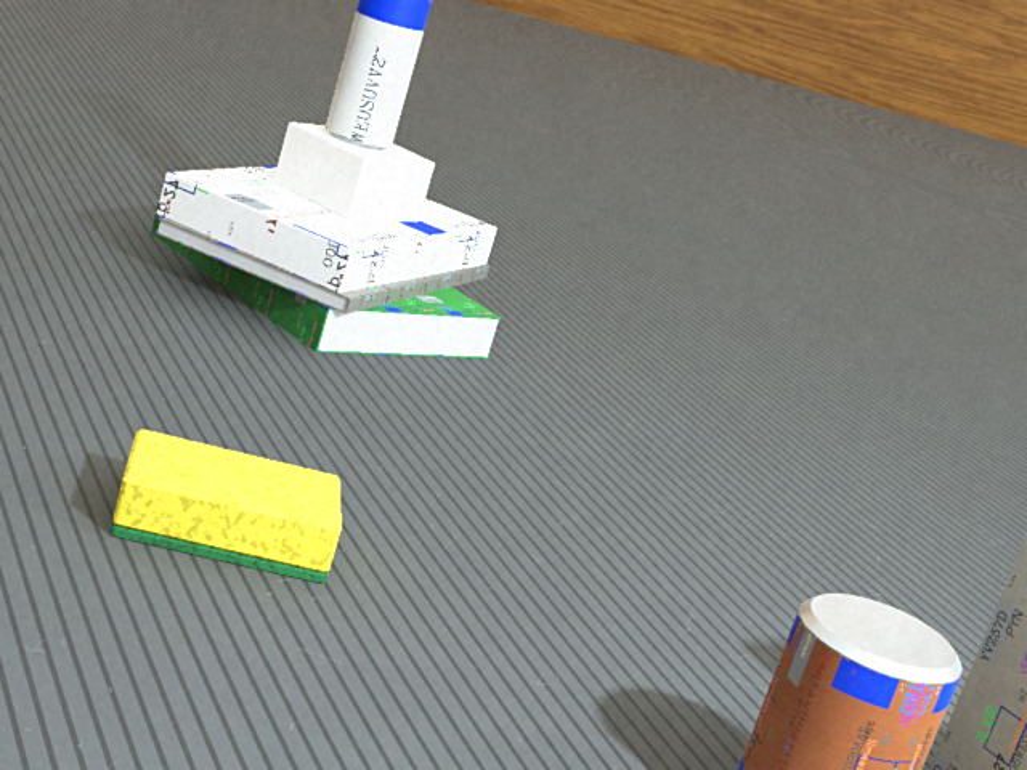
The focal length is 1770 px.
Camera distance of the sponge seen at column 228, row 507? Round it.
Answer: About 89 centimetres.
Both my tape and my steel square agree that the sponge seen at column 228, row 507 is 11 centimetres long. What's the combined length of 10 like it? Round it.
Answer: 110 centimetres.
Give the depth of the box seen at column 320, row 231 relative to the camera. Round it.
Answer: About 127 centimetres.
